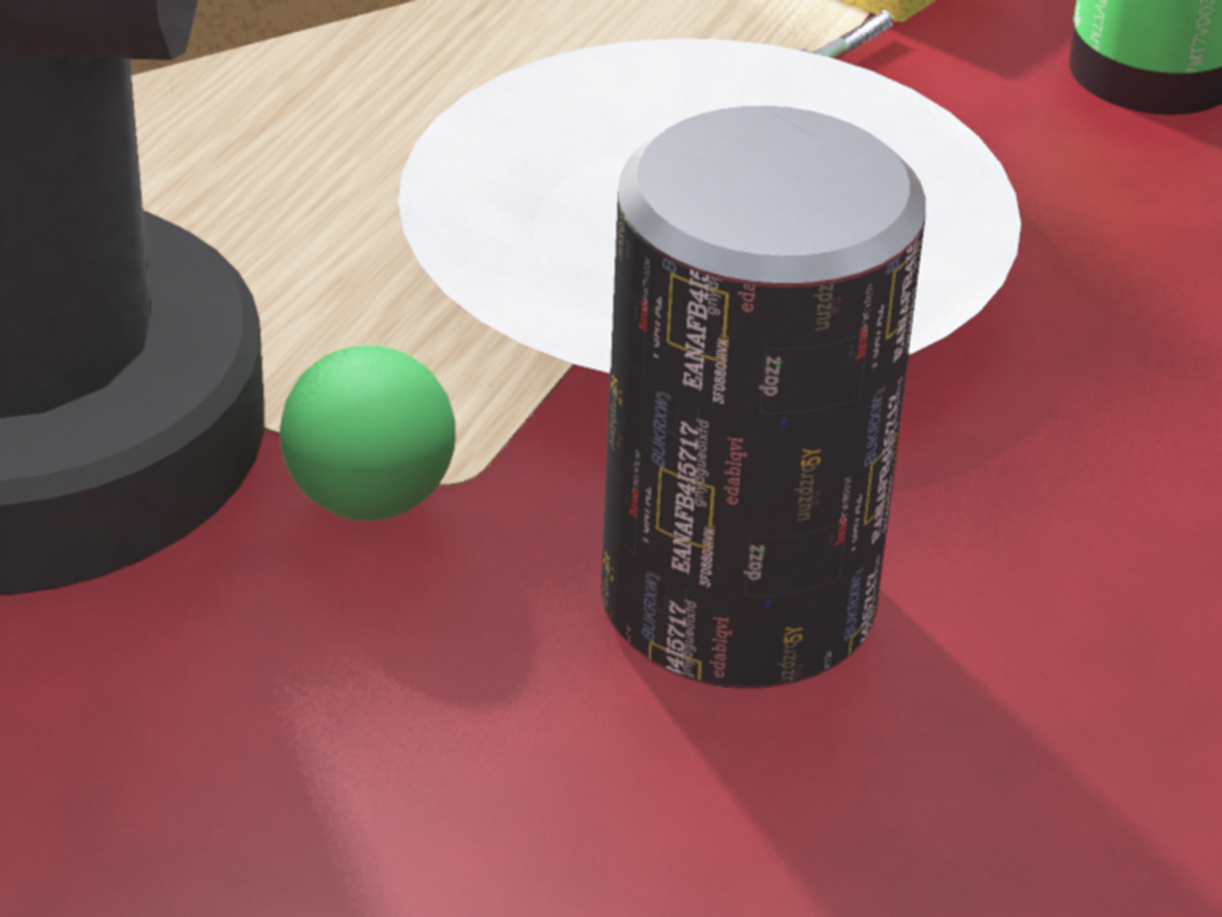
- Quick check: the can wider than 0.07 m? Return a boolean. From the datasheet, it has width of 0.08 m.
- True
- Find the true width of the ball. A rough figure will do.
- ~0.05 m
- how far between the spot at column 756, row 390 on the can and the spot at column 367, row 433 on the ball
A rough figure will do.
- ~0.14 m
